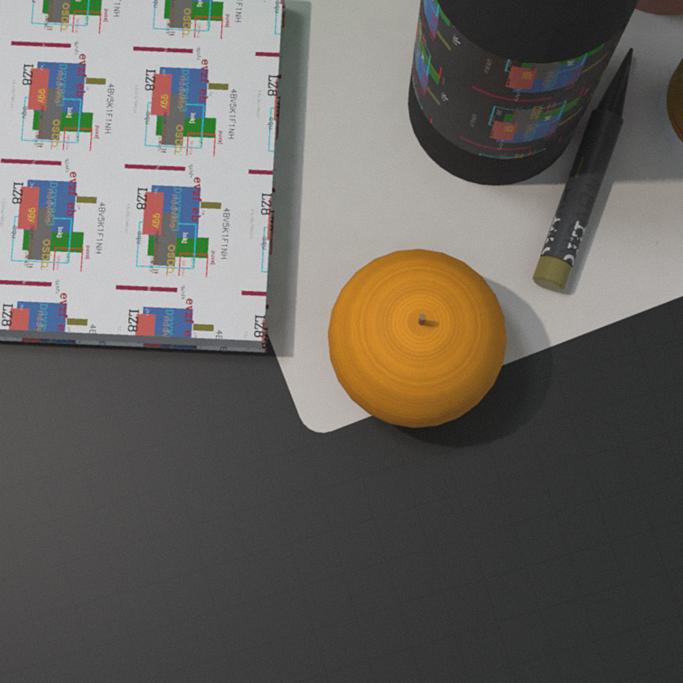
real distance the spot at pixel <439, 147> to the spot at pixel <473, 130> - 46 mm
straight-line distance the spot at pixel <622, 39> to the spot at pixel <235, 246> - 200 mm
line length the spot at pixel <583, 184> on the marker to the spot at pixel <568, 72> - 124 mm
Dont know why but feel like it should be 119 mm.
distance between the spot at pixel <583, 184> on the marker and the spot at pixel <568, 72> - 124 mm
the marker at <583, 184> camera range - 663 mm
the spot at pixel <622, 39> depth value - 691 mm
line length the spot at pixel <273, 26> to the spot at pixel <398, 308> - 146 mm
